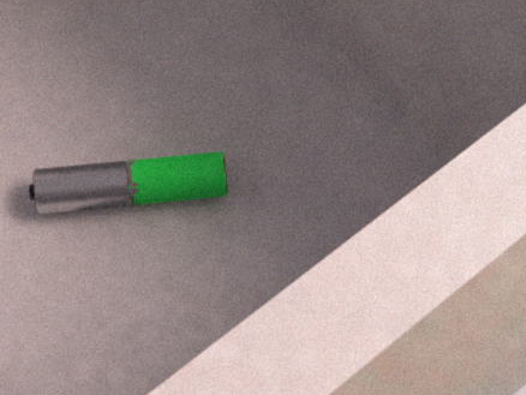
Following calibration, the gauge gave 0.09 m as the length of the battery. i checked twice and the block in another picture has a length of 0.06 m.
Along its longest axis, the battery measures 0.09 m.
